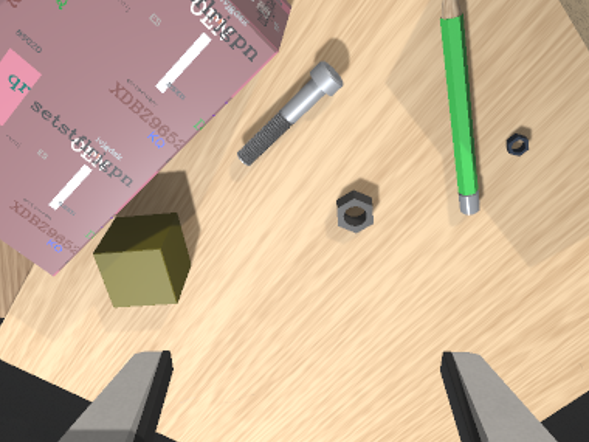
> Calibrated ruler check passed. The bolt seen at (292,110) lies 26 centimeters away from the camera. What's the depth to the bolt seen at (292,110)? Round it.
26 centimeters
